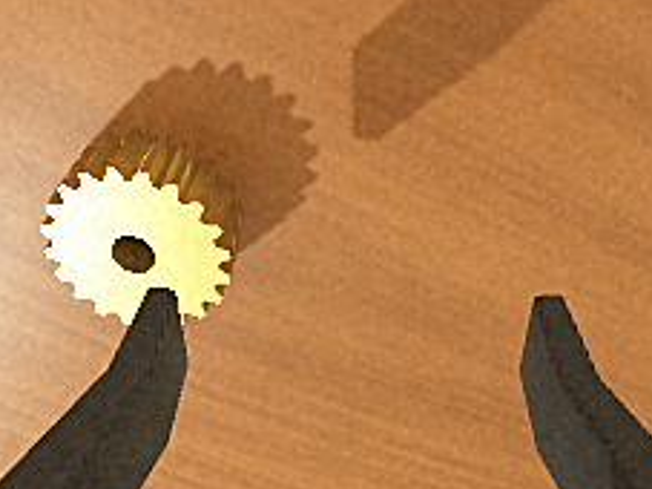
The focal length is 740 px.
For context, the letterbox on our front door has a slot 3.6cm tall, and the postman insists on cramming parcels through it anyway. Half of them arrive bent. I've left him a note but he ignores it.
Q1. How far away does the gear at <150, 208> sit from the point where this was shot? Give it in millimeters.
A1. Roughly 152mm.

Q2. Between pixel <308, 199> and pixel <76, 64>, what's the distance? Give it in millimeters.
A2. It's about 60mm.

